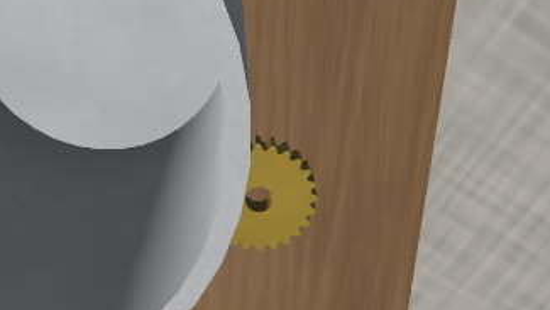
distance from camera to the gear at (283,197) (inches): 7.3
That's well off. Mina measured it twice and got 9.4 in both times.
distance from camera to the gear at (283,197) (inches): 9.4
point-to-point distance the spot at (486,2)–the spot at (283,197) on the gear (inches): 4.2
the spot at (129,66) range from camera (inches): 8.8
